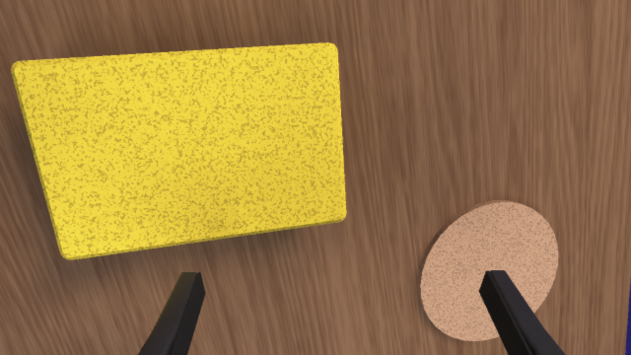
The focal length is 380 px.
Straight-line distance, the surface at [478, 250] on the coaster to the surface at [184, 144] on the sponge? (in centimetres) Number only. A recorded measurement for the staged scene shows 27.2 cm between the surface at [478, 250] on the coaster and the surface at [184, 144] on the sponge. 27.2
